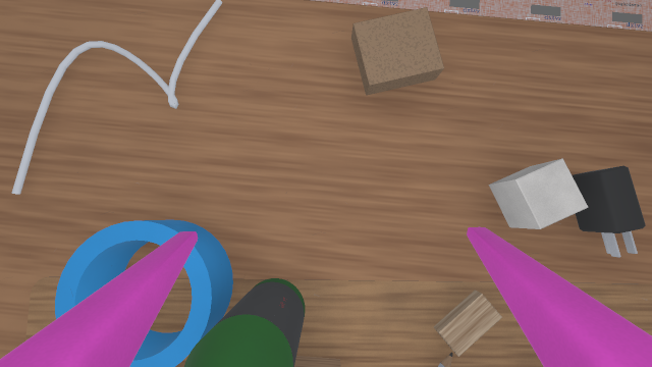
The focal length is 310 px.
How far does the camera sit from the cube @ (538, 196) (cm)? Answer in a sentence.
The z-distance from the camera to the cube @ (538, 196) is 22.3 centimeters.
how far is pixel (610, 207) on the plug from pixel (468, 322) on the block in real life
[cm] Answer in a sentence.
The 3D distance between pixel (468, 322) on the block and pixel (610, 207) on the plug comes to 13.1 centimeters.
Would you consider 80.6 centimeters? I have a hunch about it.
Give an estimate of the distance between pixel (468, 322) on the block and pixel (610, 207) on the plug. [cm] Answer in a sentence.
Taking depth into account, pixel (468, 322) on the block and pixel (610, 207) on the plug are 13.1 centimeters apart.
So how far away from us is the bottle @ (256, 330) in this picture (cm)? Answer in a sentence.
Relative to the camera, the bottle @ (256, 330) sits at a depth of 14.3 centimeters.
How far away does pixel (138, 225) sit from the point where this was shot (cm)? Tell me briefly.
The distance from the camera to pixel (138, 225) is 21 centimeters.
